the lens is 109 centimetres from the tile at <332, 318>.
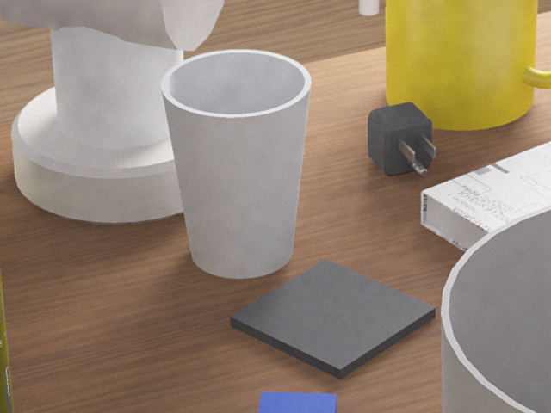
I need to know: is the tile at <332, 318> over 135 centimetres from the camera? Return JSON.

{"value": false}

